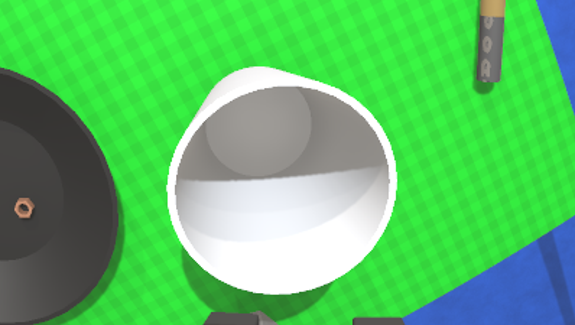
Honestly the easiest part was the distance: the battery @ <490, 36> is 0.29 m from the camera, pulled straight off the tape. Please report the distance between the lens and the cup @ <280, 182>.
0.296 m
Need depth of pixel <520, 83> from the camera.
0.313 m
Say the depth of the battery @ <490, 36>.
0.29 m
